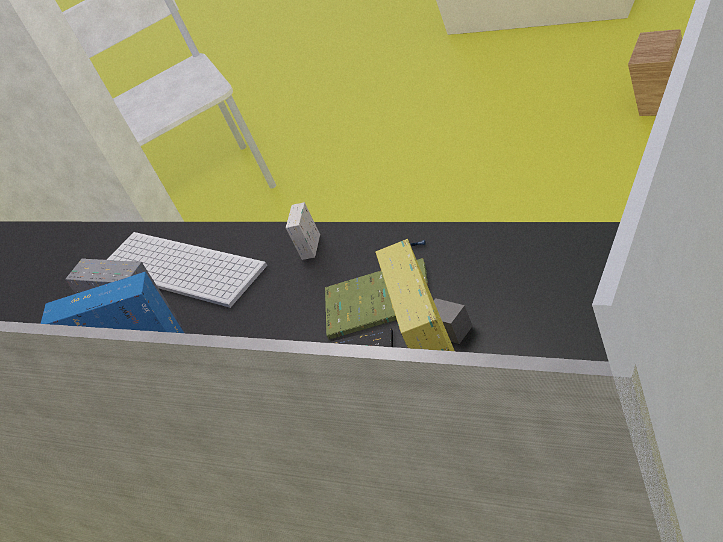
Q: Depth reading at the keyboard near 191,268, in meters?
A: About 2.38 m
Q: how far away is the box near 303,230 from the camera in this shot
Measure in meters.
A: About 2.24 m
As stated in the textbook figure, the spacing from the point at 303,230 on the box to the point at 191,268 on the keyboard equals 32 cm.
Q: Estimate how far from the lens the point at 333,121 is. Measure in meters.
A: About 4.81 m
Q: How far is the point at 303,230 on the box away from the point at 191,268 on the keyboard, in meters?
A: 0.32 m
